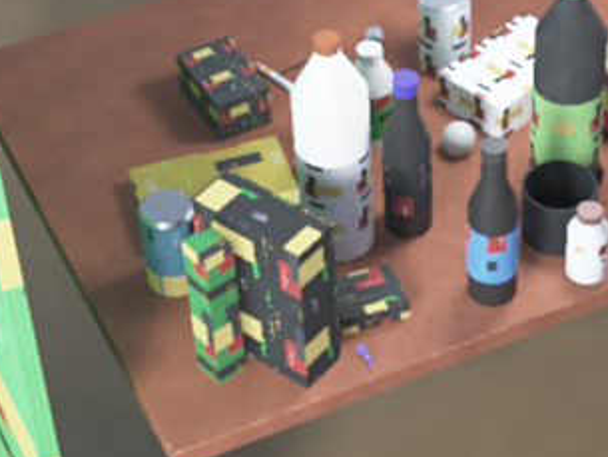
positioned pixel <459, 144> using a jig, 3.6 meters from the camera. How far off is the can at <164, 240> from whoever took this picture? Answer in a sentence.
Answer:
The camera is 3.33 meters from the can at <164, 240>.
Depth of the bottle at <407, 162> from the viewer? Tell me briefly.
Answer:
3.38 meters.
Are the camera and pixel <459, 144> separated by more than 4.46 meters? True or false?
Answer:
false
